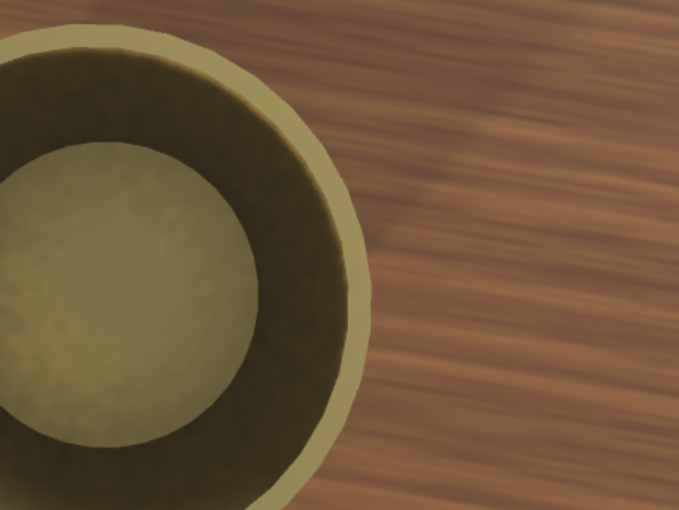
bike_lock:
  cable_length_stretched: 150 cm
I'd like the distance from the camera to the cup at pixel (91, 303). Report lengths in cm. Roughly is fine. 78
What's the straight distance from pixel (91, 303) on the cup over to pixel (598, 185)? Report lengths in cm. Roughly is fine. 8
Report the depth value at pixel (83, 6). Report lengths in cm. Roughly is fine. 79
